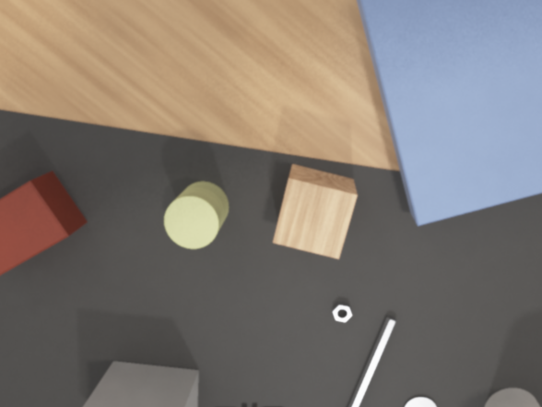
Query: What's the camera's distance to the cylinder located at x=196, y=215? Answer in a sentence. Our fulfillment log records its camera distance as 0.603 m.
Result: Measured from the camera, the cylinder located at x=196, y=215 is 0.603 m away.
